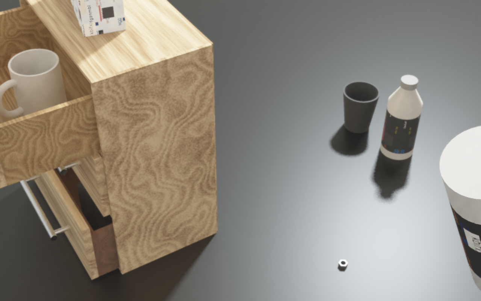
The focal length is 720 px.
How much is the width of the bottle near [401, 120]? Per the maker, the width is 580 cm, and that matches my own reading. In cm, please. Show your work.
580 cm can't be right, so I'll go by the picture.
Distance from the camera ≈ 132.2 cm
Edge pixels: (385, 114), (419, 120)
Size in the image = sqrt((419 - 385)^2 + (120 - 114)^2) = 35 px
Real size = distance from the camera * size in the image / focal length = 132.2 * 35 / 720 = 6.4 cm
